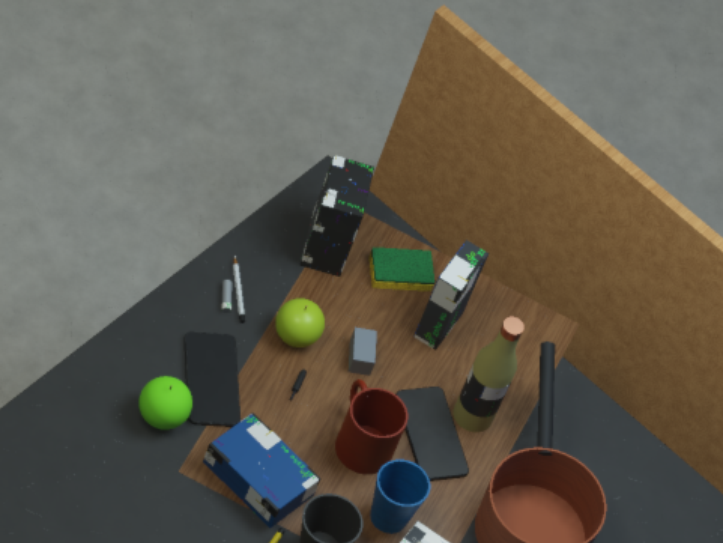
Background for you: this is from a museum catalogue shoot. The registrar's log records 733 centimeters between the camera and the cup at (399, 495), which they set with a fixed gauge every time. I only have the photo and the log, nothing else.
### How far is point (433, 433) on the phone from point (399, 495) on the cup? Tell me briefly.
It comes to 19 centimeters.

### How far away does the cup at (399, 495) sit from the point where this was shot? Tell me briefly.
Using the given value, 733 centimeters.

